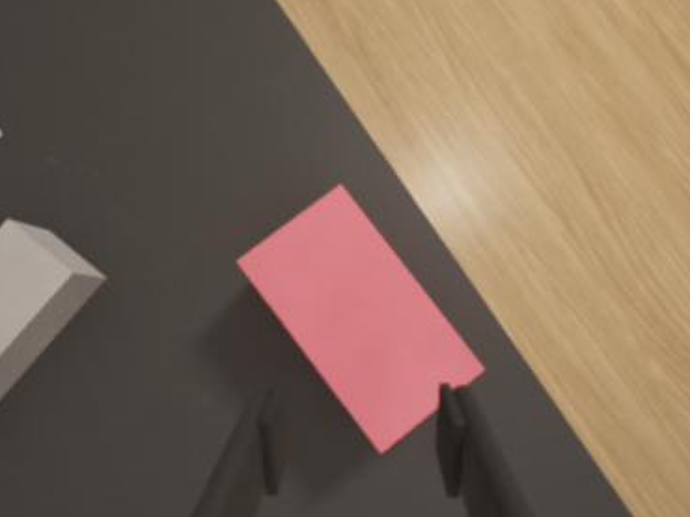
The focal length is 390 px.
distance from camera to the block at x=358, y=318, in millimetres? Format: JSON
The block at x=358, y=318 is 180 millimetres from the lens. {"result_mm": 180}
